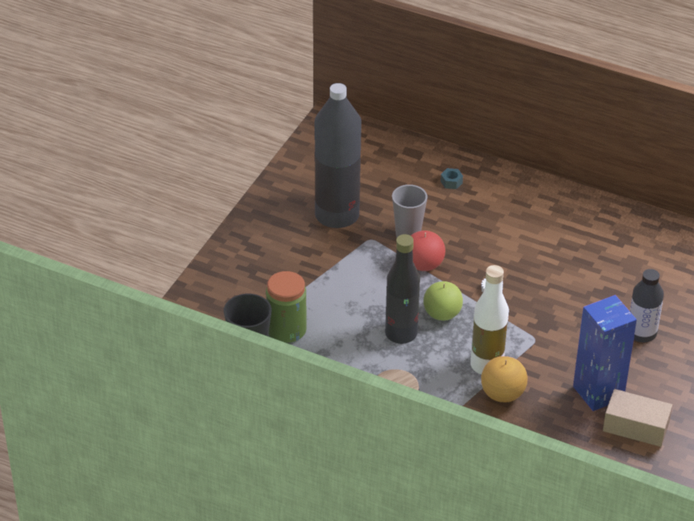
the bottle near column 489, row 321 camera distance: 341 centimeters
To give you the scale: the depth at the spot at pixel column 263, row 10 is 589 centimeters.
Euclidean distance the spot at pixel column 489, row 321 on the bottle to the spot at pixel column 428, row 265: 29 centimeters
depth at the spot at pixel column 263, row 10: 589 centimeters
